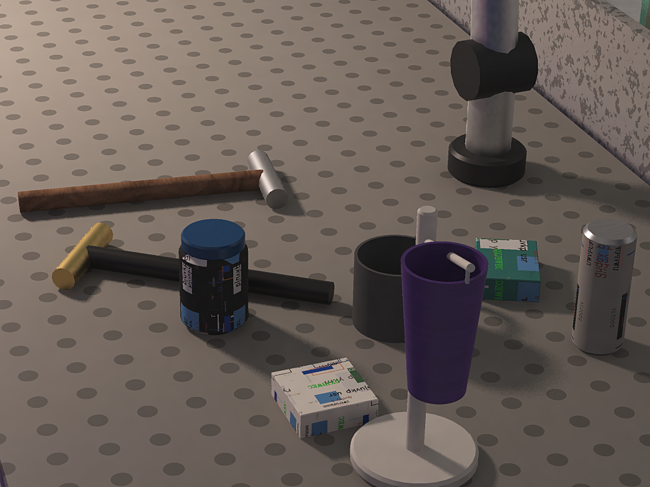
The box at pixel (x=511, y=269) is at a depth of 172 cm.
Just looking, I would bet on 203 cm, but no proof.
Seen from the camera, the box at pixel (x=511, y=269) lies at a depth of 172 cm.
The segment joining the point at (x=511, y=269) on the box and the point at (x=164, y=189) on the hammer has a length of 44 cm.
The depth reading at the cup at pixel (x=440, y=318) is 120 cm.
